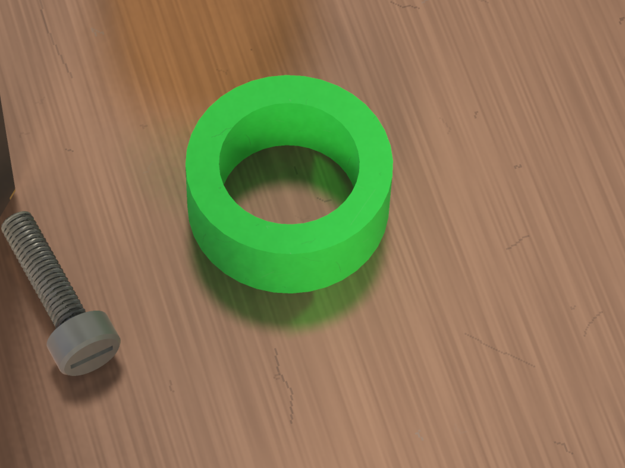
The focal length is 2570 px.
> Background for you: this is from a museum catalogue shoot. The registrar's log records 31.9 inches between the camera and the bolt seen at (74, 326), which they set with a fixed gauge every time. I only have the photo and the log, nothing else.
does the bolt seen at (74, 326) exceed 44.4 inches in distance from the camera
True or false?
False
